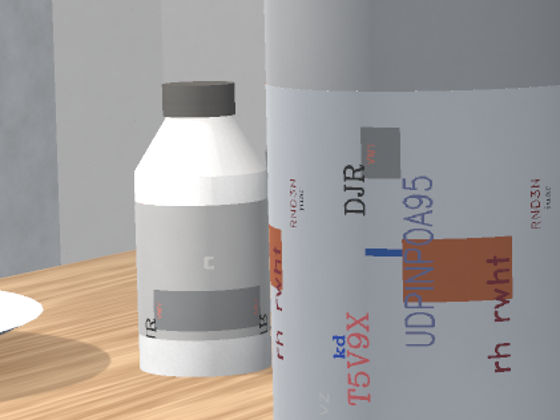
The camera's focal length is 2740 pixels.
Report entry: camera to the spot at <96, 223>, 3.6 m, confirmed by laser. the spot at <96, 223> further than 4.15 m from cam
no

